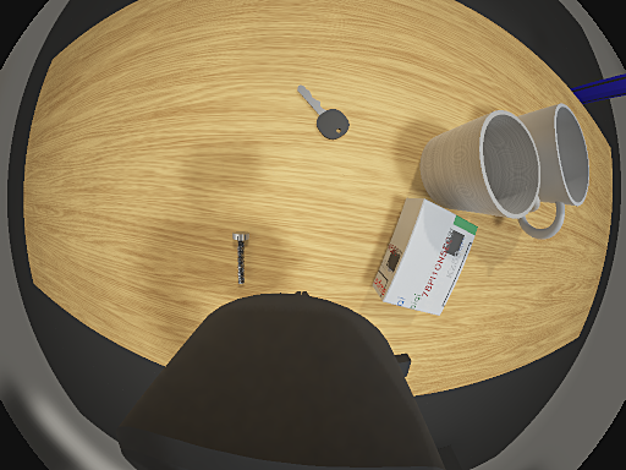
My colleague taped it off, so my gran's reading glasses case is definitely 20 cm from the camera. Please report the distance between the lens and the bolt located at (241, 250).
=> Around 17.6 cm
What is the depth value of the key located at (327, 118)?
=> Around 16.3 cm
